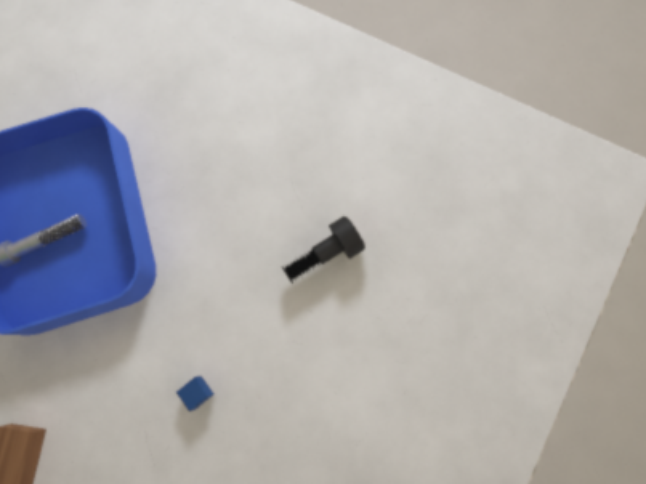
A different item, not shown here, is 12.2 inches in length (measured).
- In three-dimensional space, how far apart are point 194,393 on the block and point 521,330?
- Approx. 9.5 inches
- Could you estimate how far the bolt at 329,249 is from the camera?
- Approx. 14.8 inches
